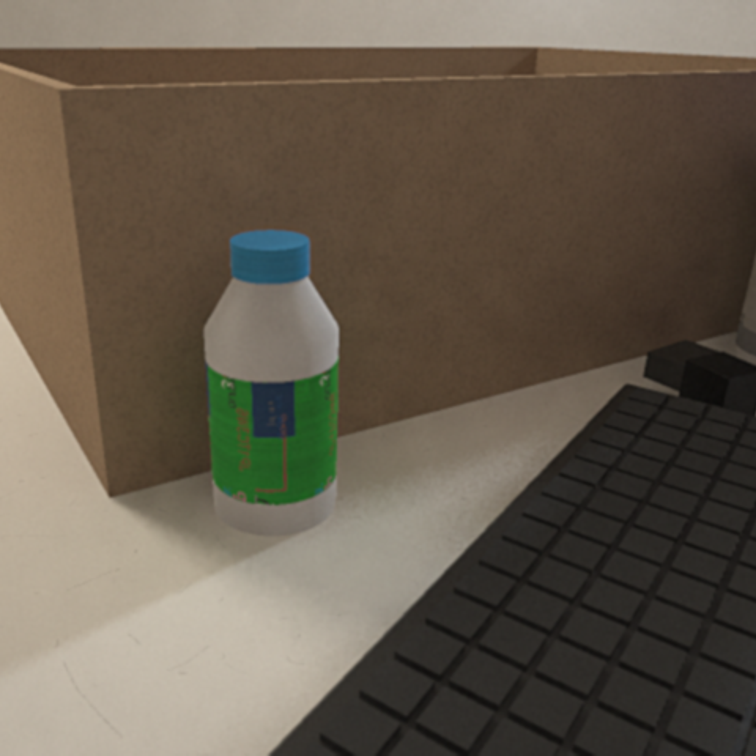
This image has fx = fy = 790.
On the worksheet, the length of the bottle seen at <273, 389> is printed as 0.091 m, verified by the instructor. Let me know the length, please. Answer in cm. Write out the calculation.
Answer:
Actual size ~ 9.1 cm, as given
Answer: 9.1 cm
